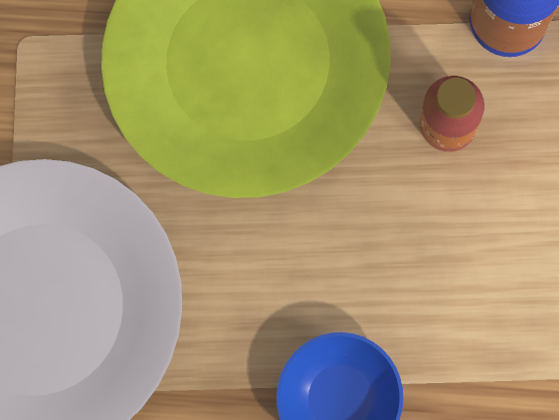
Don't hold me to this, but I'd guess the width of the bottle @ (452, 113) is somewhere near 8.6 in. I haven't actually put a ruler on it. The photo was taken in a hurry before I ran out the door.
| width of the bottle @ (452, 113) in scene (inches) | 1.8 |
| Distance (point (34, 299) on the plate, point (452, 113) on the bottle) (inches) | 14.9 |
